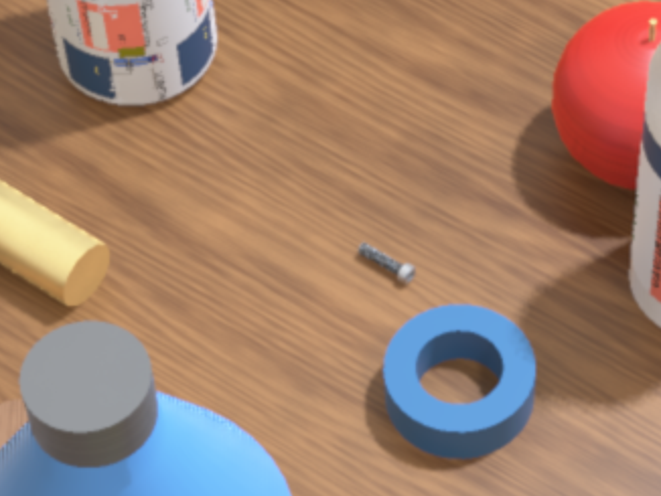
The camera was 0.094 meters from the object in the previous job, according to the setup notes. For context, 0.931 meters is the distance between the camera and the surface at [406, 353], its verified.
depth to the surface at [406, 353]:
0.931 meters
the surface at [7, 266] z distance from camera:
0.973 meters
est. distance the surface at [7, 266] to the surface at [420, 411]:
0.172 meters
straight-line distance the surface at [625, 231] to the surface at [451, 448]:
0.122 meters
